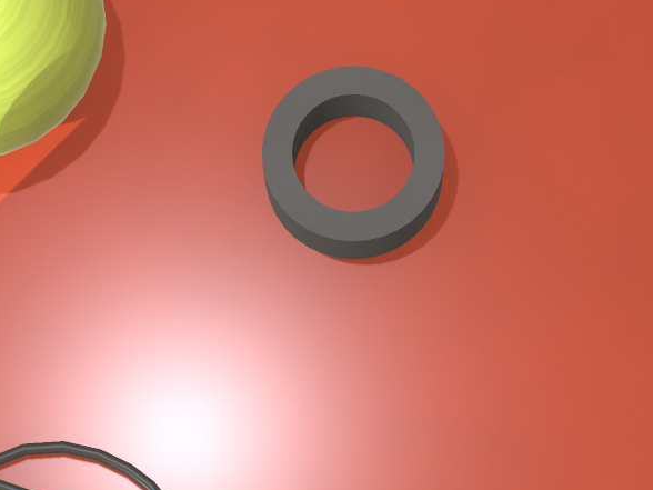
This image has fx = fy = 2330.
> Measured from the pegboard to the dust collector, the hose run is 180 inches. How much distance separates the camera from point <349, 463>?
about 23.8 inches
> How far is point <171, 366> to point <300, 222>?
about 2 inches
